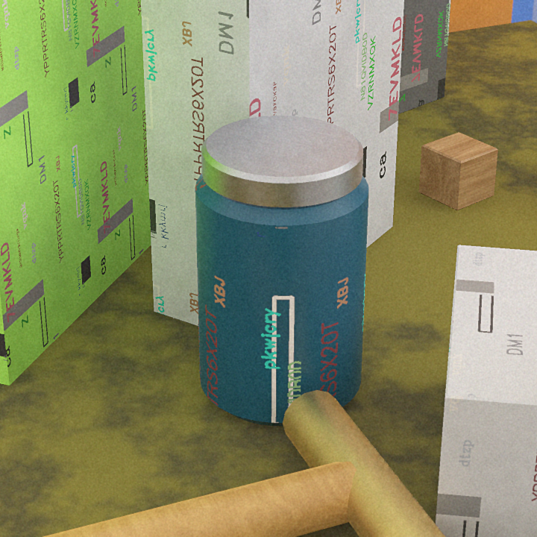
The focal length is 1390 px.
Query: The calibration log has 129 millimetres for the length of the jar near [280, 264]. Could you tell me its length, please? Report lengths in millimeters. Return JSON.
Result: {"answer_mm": 129}
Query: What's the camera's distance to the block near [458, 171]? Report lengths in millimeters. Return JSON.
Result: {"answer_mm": 766}
